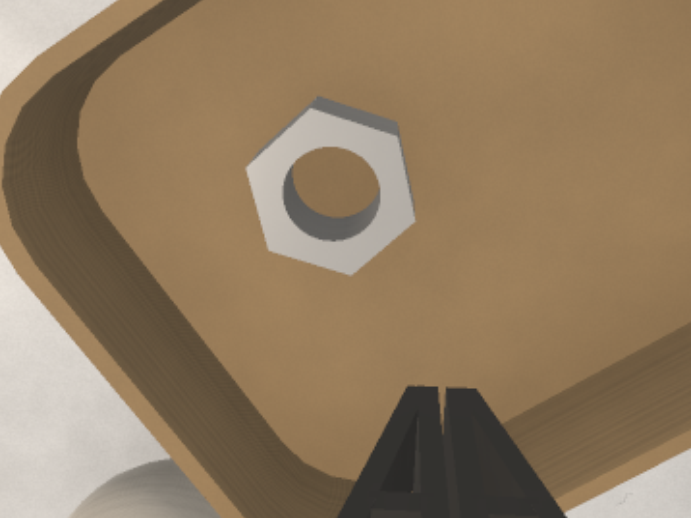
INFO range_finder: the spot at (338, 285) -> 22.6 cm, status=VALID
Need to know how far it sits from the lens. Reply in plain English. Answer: The camera is separated from the spot at (338, 285) by 22.6 cm.
